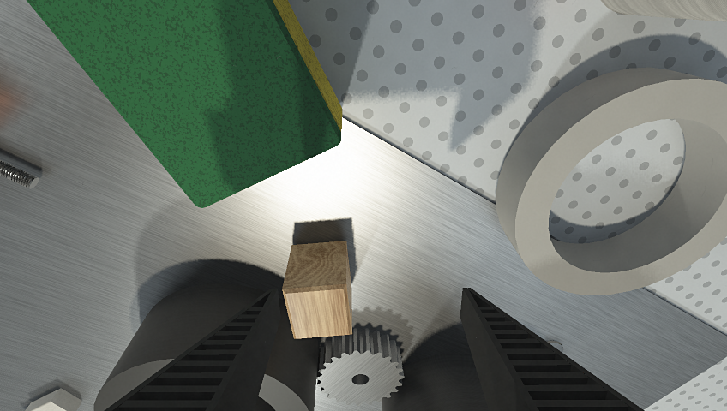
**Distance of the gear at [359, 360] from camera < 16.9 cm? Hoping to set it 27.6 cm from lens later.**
No.

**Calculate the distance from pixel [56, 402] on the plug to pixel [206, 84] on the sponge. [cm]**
Around 25.2 cm.

